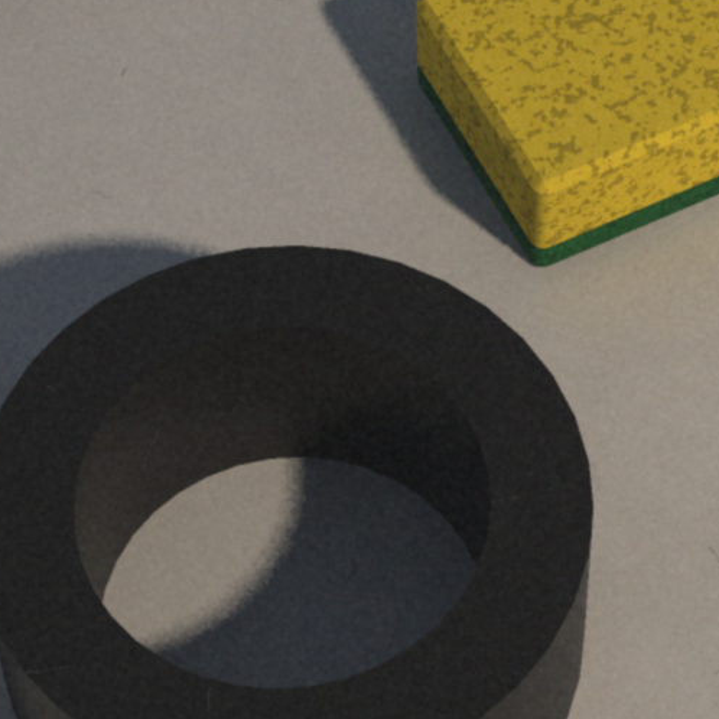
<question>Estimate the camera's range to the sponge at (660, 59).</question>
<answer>65.3 cm</answer>
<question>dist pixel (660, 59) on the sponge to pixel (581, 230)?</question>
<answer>3.9 cm</answer>
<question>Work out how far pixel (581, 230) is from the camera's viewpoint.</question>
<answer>65.4 cm</answer>
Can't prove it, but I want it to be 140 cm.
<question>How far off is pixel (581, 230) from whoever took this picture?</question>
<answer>65.4 cm</answer>
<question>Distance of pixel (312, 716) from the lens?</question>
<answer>55.3 cm</answer>
